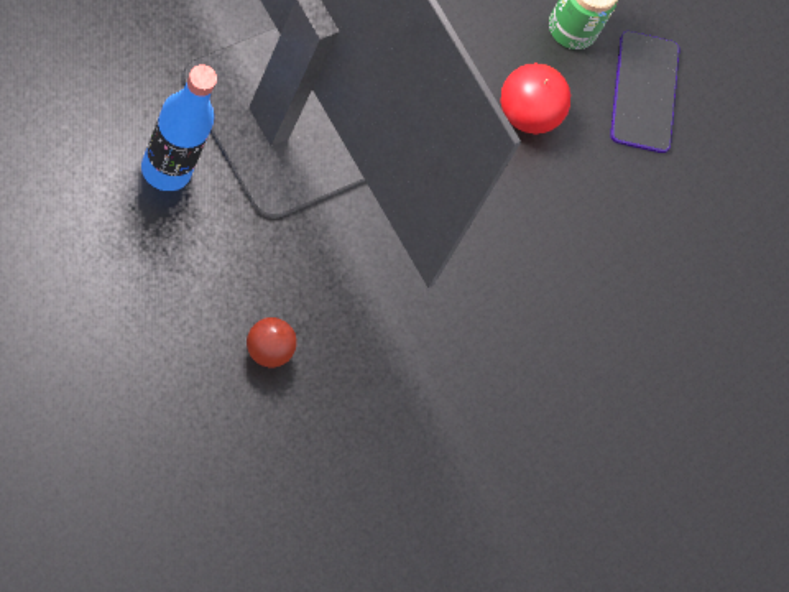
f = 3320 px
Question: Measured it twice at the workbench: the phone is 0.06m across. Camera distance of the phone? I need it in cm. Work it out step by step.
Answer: True size: about 6.0 cm (from the question)
Edge pixels: (614, 89), (675, 95)
Size in the image = sqrt((675 - 614)^2 + (95 - 89)^2) = 61 px
Depth = focal length * true size / size in the image = 3320 * 6.0 / 61 = 326.6 cm
